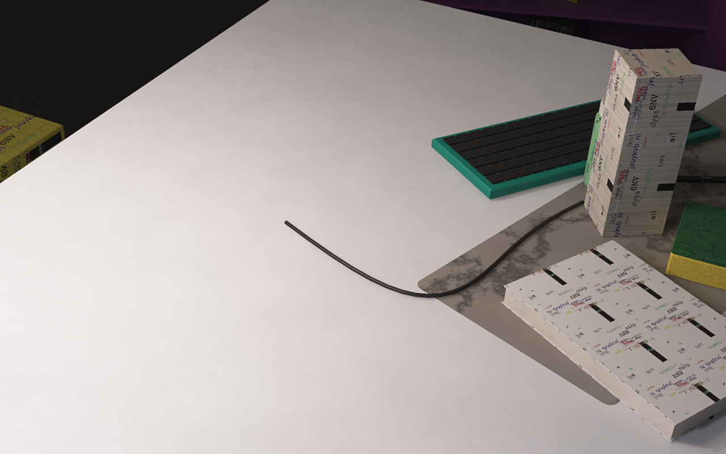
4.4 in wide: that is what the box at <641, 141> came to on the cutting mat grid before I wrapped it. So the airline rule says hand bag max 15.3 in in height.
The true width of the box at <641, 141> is 4.4 in.
